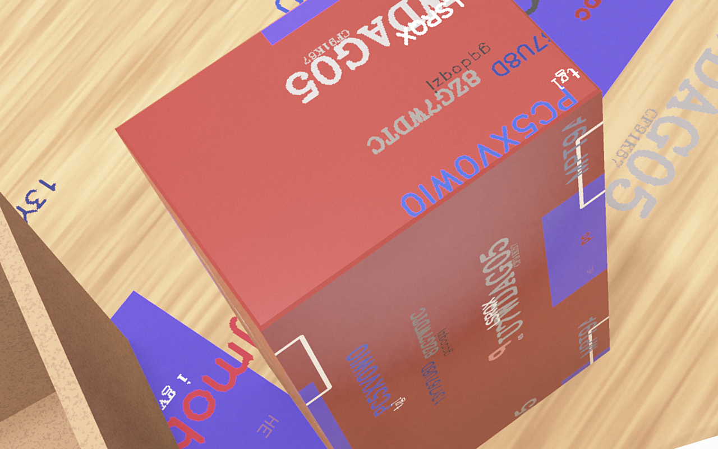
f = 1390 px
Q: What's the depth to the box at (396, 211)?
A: Roughly 0.301 metres
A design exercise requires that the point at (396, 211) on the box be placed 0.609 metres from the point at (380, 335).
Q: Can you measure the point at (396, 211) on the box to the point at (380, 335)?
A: Roughly 0.043 metres
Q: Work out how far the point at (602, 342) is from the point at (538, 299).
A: Roughly 0.068 metres
